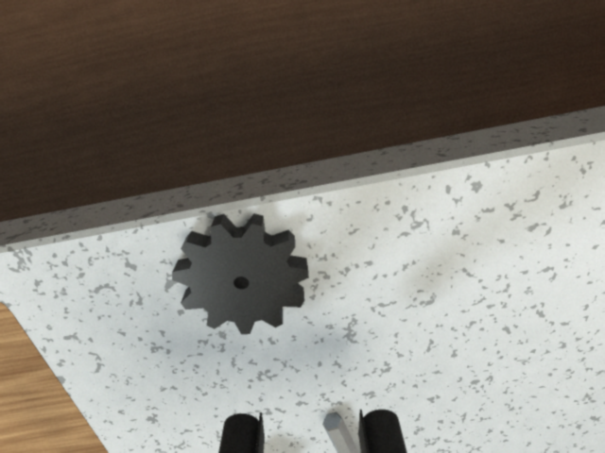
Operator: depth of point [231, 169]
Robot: Its depth is about 798 mm.
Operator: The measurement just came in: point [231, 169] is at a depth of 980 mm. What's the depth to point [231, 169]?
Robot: No need to estimate: it's 980 mm.
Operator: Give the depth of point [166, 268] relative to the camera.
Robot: That's 172 mm.
